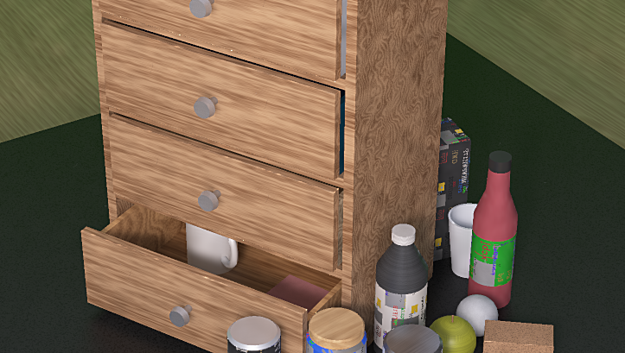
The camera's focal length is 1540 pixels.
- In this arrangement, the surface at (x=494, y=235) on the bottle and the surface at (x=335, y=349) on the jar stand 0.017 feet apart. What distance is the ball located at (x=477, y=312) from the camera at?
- around 6.7 feet
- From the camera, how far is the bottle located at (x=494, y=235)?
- around 6.8 feet
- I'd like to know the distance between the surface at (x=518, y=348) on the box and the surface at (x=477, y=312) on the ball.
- around 0.3 feet
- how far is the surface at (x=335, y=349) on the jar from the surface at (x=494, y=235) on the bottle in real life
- Roughly 1 foot. The 0.017 feet figure must have the wrong number or unit.
